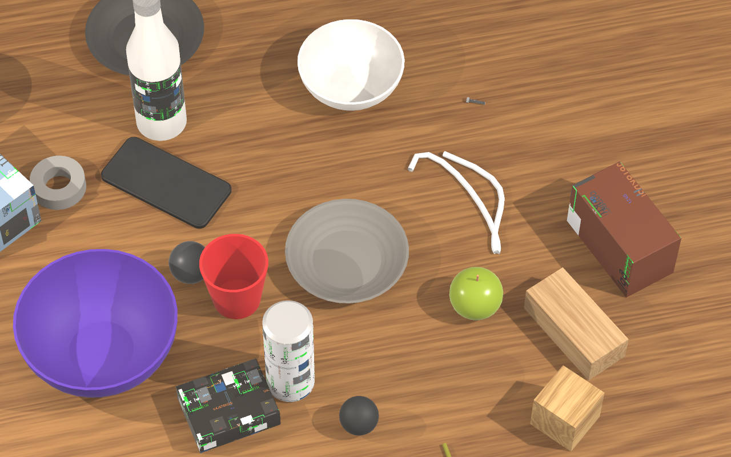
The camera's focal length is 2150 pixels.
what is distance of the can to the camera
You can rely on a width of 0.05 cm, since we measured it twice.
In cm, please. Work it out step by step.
0.05 cm can't be right, so I'll go by the picture.
Actual size ≈ 5.2 cm
Opposite edges: (264, 352), (314, 349)
Apparent size = √((314 − 264)² + (352 − 349)²) = 50 px
Depth = focal length × actual size ÷ apparent size = 2150 × 5.2 ÷ 50 = 223.6 cm
